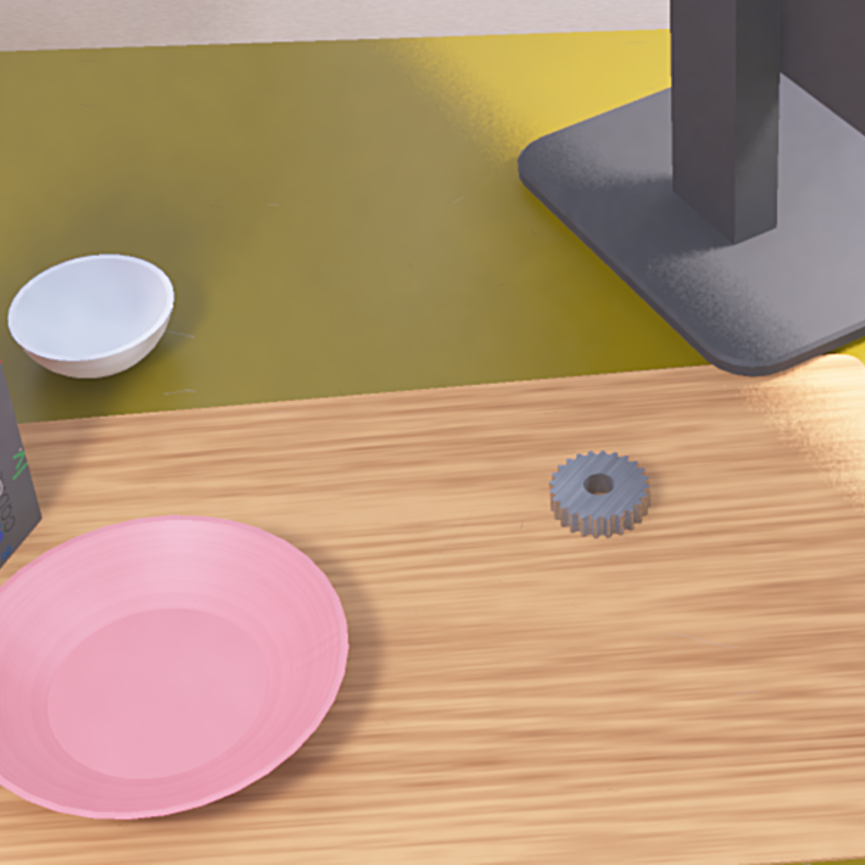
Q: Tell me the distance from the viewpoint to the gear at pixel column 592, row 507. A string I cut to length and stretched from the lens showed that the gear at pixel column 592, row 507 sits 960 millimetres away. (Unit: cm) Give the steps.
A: Distance from the camera = 96.0 cm (your figure)
There's nothing to calculate: the depth is 96.0 cm.
